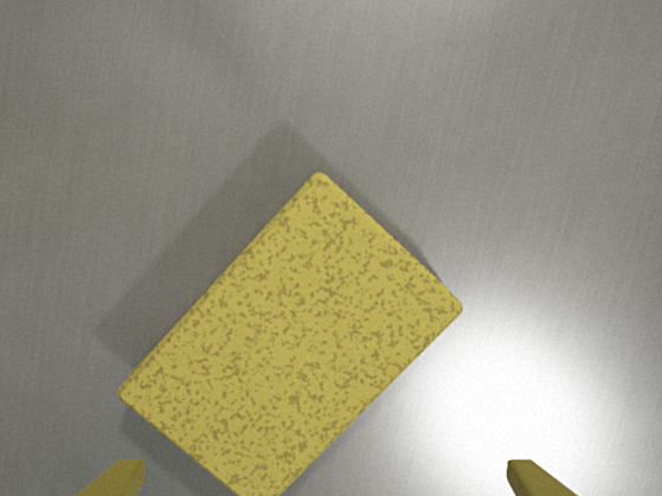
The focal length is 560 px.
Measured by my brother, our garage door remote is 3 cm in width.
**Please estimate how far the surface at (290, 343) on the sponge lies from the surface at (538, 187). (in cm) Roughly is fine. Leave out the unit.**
12

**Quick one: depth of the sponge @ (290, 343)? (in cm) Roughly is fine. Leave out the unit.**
21

